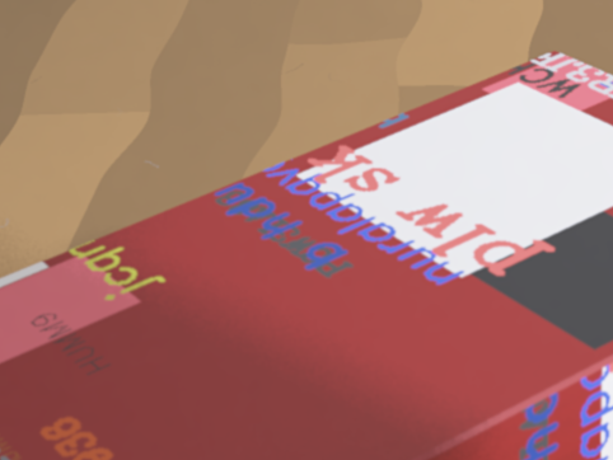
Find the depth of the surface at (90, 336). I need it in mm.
289 mm.
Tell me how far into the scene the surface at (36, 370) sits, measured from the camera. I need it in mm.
281 mm.
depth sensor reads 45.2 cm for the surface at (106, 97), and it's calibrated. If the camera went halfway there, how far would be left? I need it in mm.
226 mm.
